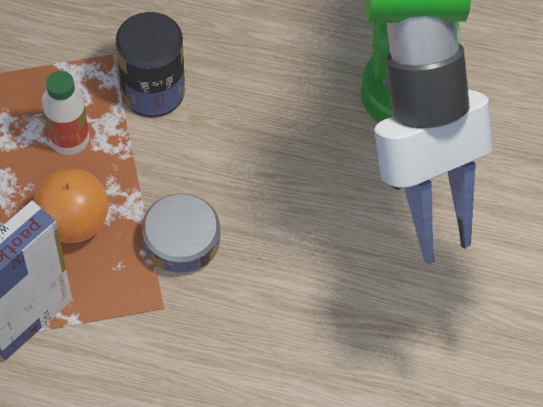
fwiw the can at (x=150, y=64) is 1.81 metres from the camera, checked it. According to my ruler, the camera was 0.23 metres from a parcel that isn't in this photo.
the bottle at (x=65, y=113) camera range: 1.8 metres
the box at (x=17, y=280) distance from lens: 1.63 metres
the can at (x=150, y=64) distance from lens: 1.81 metres
